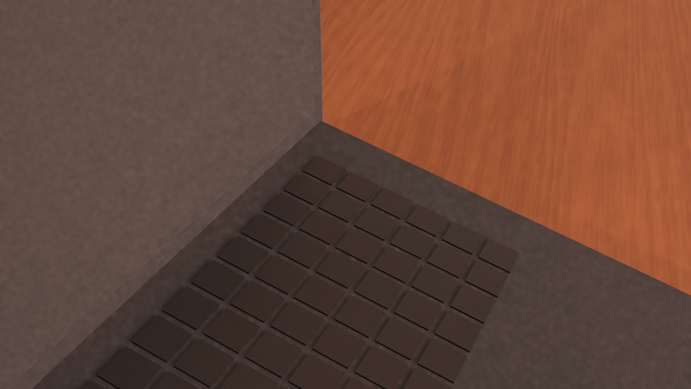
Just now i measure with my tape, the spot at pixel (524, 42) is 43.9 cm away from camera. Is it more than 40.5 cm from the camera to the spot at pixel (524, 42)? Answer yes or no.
Yes
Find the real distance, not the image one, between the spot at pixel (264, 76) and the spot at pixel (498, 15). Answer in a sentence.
It comes to 22.3 cm.
